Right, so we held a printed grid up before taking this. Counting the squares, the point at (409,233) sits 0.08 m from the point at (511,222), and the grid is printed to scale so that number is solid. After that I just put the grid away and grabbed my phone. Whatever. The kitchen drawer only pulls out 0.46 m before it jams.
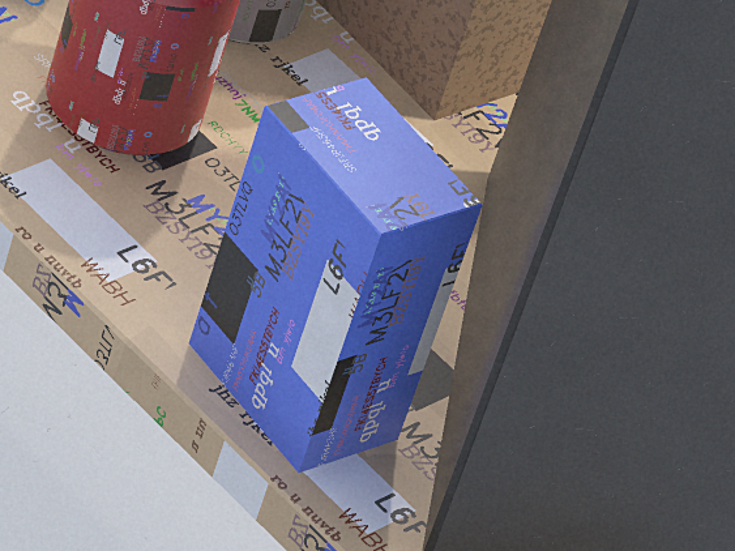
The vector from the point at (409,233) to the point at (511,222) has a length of 0.08 m.
